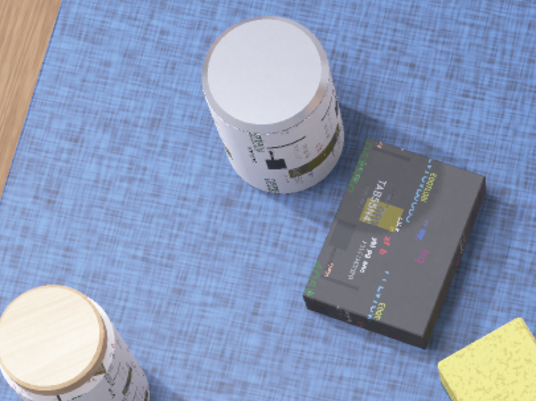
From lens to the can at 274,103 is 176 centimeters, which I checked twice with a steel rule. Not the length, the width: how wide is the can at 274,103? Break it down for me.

Distance = 176.0 cm (given)
Endpoints: (215, 122), (334, 87)
Span in pixels = √((334 - 215)² + (122 - 87)²) = 124 px
Focal length ≈ 2190 px
Real span = distance × span in pixels / focal length = 176.0 × 124 / 2190 = 10.0 cm
